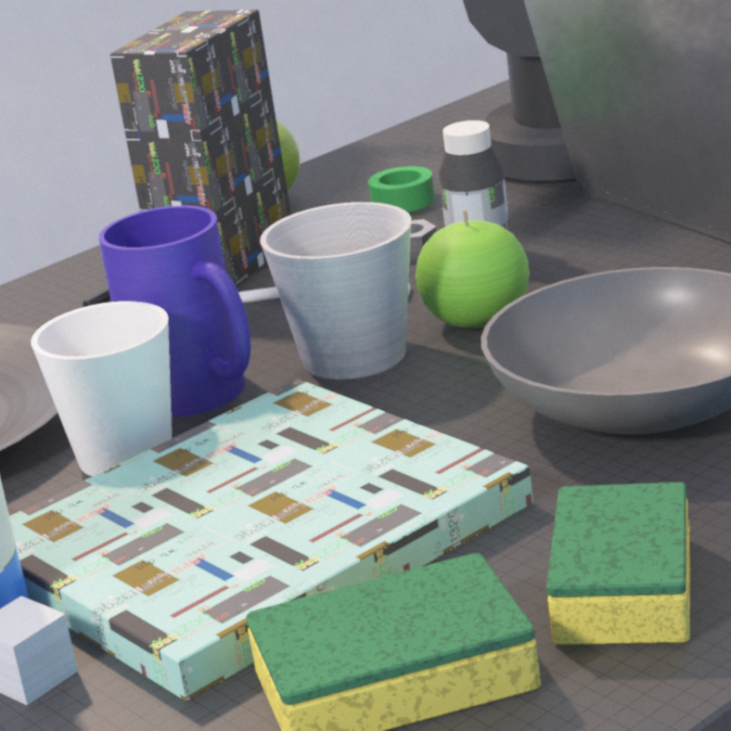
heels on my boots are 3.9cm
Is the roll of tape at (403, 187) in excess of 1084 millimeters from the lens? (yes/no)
yes
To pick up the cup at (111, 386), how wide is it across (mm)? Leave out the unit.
66
